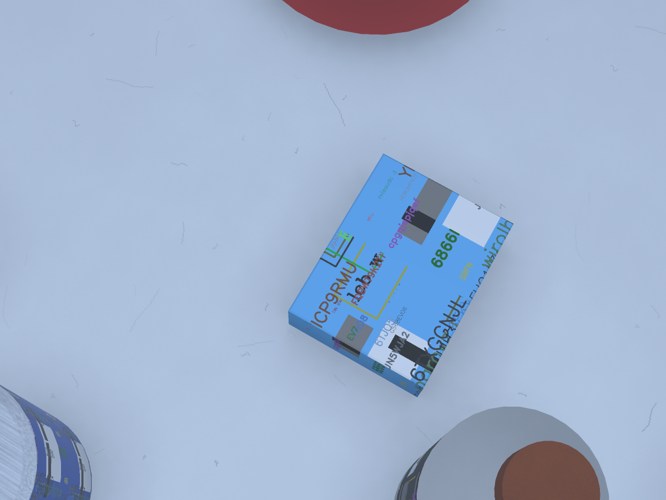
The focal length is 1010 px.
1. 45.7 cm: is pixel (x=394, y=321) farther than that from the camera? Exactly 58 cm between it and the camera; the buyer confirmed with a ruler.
Yep.
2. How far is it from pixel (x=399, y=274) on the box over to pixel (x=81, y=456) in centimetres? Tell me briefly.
I get 20.7 cm.
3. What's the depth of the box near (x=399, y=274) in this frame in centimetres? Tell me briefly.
58.8 cm from the camera.
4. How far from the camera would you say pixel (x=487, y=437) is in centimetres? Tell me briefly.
That's 42.8 cm.
